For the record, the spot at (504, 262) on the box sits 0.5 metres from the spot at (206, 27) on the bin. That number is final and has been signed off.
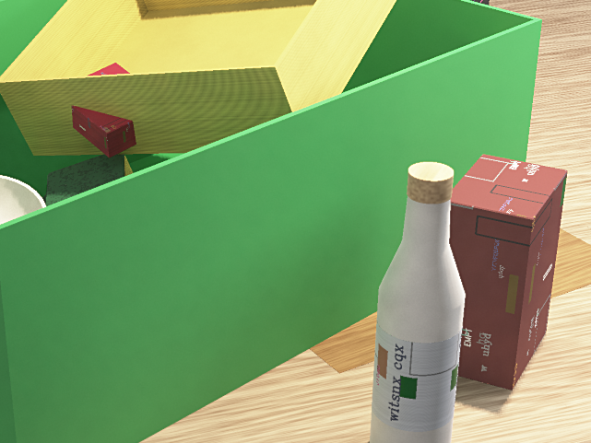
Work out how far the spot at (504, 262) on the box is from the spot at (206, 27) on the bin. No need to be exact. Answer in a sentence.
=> A straight line from the spot at (504, 262) on the box to the spot at (206, 27) on the bin would be 0.5 metres long.
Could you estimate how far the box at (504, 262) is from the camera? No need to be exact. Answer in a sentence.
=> The depth of the box at (504, 262) is 1.17 metres.
